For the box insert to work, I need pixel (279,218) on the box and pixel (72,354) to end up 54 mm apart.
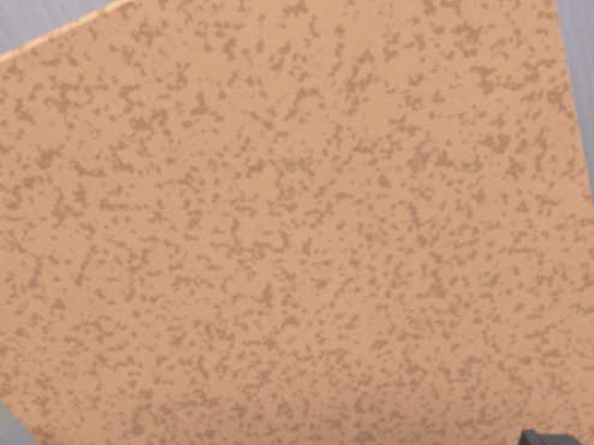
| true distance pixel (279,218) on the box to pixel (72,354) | 47 mm |
